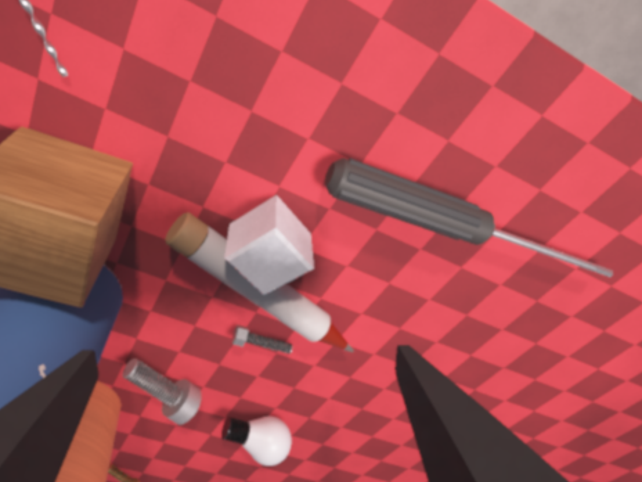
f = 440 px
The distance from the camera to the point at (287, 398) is 11.2 in.
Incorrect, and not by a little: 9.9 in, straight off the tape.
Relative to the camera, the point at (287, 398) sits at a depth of 9.9 in.
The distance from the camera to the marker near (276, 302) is 7.2 in.
